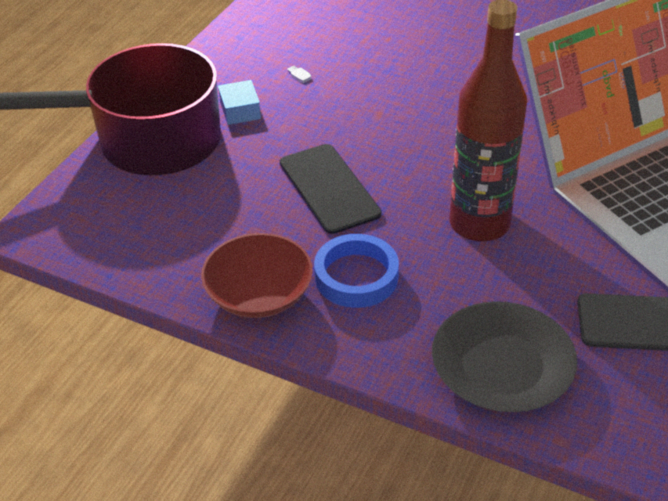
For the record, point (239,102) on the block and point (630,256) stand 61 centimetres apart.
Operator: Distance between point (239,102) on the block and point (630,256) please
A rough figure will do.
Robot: It comes to 61 centimetres.
